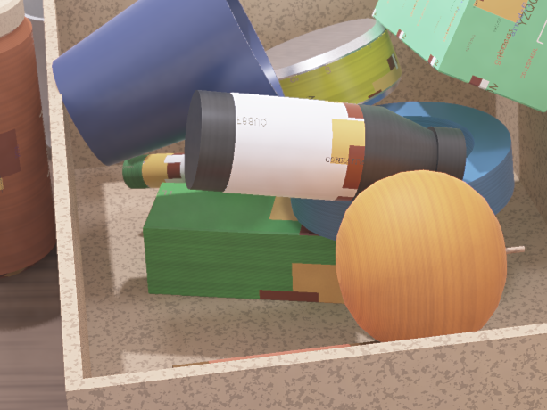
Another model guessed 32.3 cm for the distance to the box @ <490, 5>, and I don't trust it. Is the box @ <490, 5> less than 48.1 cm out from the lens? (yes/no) no
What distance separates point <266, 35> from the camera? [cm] It's 86.6 cm away.
